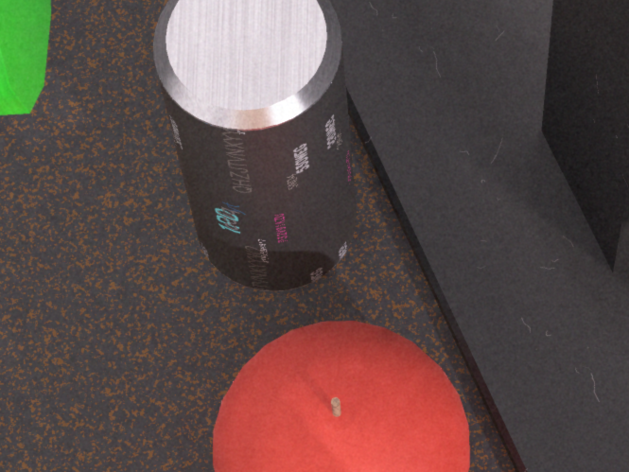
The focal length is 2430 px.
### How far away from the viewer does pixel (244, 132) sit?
67.4 centimetres

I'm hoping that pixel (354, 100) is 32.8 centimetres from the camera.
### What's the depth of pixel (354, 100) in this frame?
80.4 centimetres

